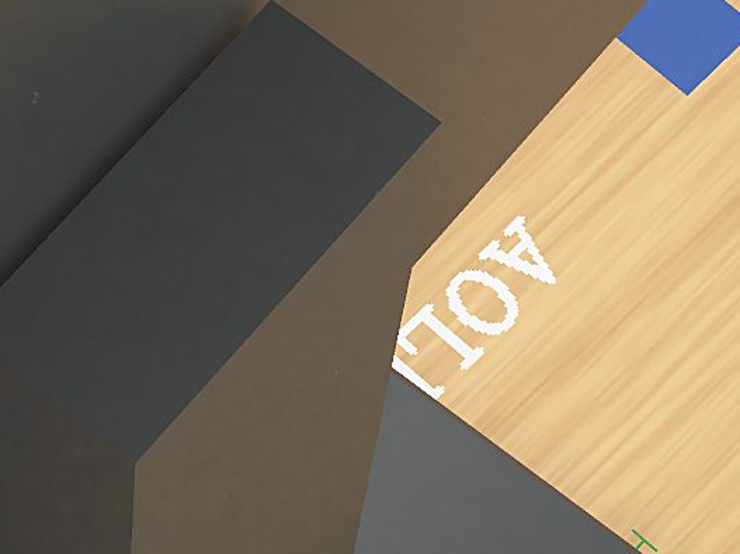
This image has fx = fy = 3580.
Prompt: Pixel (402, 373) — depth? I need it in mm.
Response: Approximately 703 mm

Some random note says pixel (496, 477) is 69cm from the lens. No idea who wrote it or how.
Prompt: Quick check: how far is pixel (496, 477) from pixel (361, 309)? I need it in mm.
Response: Approximately 253 mm

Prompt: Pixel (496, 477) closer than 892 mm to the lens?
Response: Yes

